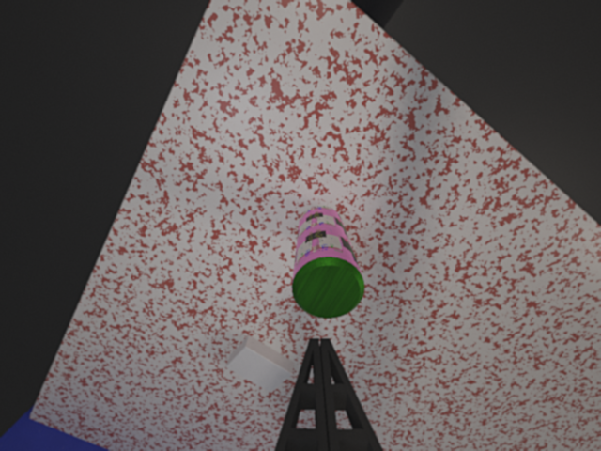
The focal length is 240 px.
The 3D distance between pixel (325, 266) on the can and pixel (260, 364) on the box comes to 0.268 m.
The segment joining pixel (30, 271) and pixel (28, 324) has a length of 0.412 m.
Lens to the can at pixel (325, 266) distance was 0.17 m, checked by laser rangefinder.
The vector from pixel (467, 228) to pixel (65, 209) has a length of 1.665 m.
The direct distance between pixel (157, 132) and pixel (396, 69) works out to 0.262 m.
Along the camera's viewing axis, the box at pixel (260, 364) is 0.363 m out.
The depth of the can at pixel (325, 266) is 0.17 m.
